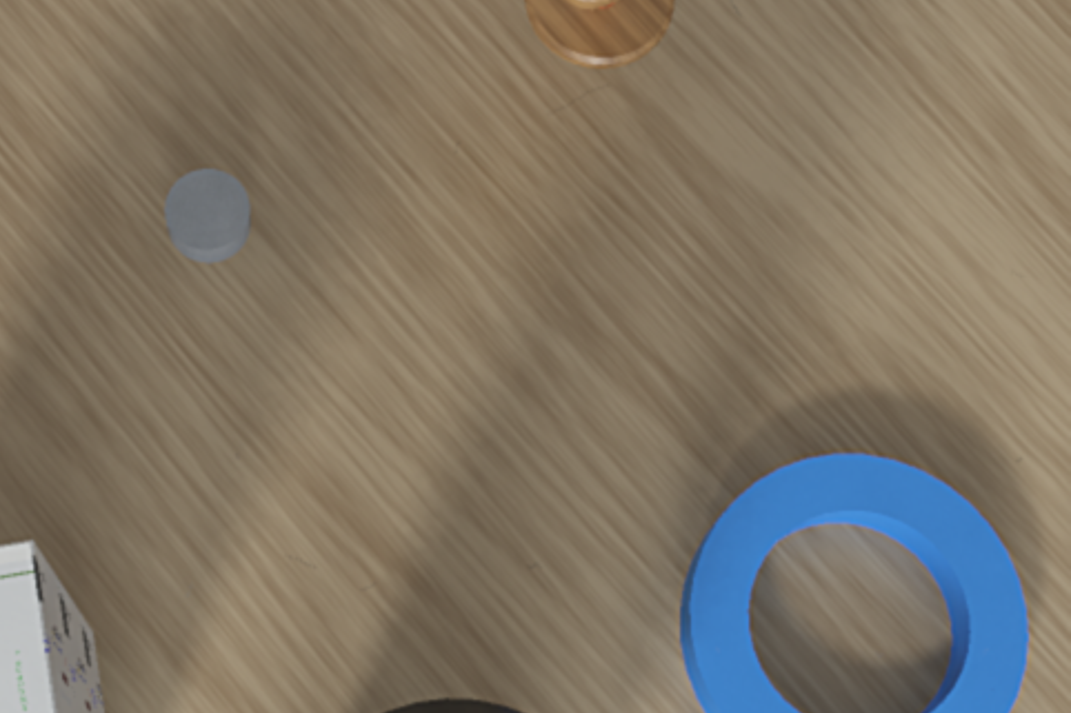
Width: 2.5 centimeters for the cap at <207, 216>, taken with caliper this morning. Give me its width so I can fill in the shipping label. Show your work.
Actual size ≈ 2.5 cm, as given
Answer: 2.5 cm
